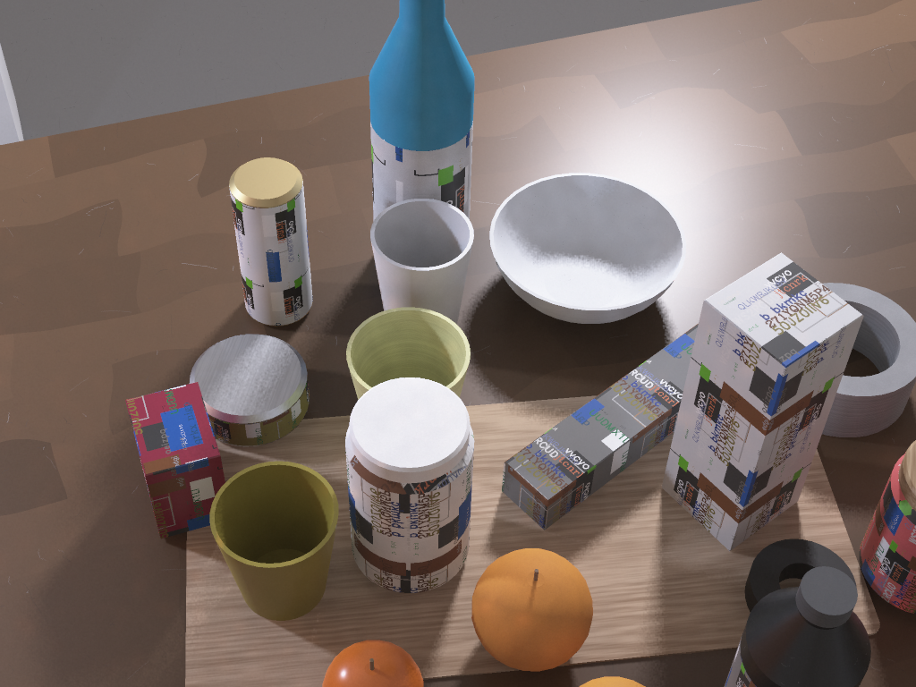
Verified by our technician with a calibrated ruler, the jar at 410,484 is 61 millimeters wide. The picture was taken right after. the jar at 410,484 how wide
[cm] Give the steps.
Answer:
True size ≈ 6.1 cm (your figure)
There's nothing to calculate: the width is 6.1 cm.
